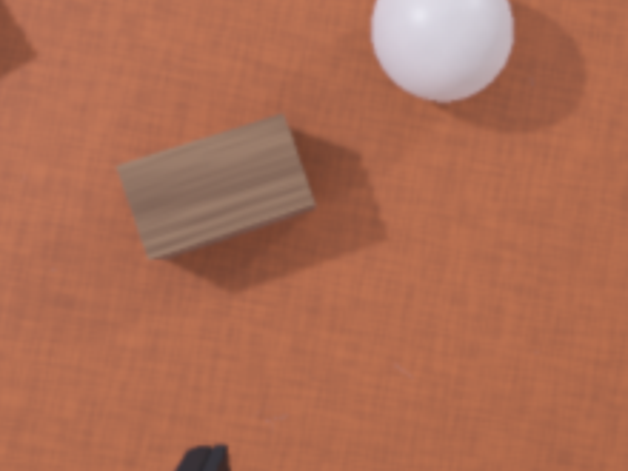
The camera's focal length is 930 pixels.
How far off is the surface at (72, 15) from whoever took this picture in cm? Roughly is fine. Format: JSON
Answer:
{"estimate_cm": 47}
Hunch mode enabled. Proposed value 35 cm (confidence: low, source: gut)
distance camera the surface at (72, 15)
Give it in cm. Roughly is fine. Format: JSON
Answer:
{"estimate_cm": 47}
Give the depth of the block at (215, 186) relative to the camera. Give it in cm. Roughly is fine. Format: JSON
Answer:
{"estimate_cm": 42}
